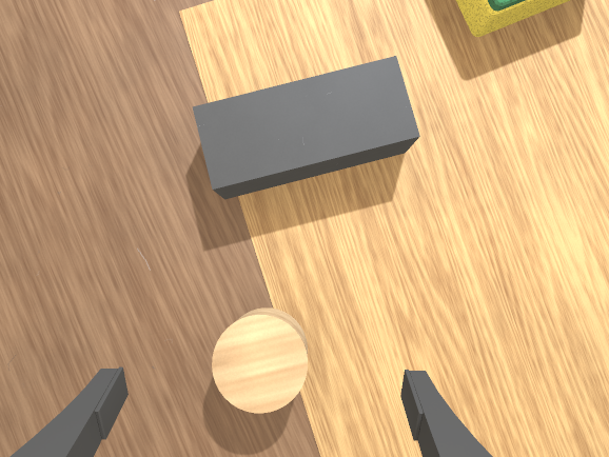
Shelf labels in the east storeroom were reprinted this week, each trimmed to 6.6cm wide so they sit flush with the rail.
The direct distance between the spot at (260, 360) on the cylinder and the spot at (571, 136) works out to 20.4cm.
